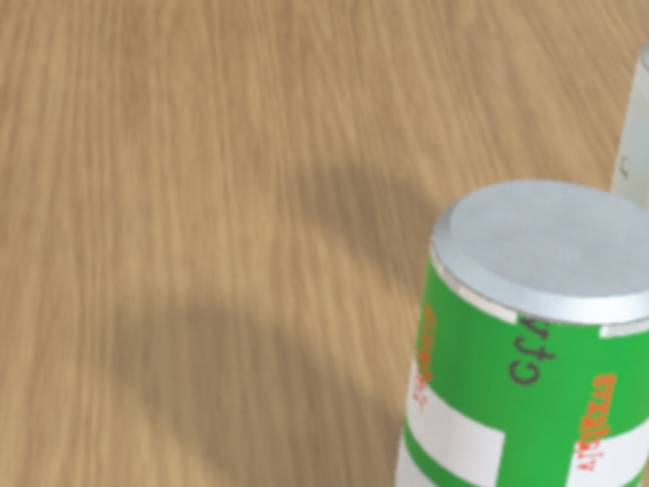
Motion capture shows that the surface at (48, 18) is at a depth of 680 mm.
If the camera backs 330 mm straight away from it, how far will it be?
1010 mm

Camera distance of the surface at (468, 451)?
356 mm

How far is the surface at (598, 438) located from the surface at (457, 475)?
32 mm

